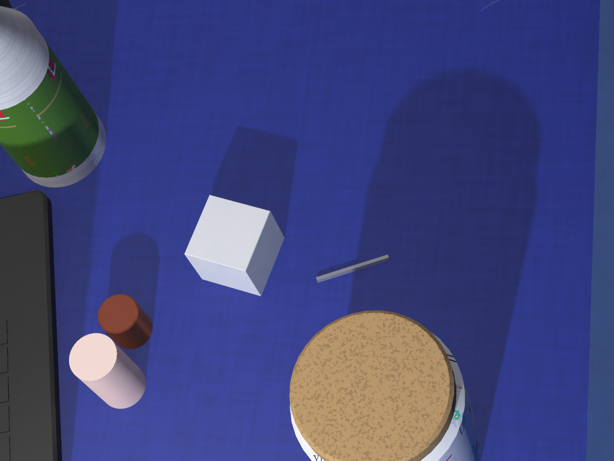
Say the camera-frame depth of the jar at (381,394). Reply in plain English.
Around 0.666 meters.
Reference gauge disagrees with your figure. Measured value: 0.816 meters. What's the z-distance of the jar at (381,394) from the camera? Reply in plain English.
From what you told me, 0.816 meters.
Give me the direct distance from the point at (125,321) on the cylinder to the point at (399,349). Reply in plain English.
It comes to 0.253 meters.
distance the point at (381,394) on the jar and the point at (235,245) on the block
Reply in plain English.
It comes to 0.214 meters.
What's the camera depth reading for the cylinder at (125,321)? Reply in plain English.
Depth: 0.992 meters.
